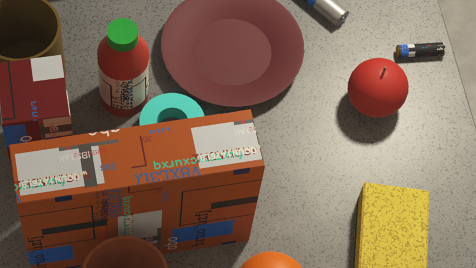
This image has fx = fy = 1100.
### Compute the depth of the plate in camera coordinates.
116.9 cm

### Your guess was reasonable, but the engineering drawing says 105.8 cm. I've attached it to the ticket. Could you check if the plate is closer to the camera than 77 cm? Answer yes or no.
no

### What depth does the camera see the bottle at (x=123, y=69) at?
95.7 cm

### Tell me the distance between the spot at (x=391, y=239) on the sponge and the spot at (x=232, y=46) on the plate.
25.1 cm

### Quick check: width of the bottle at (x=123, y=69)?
4.5 cm

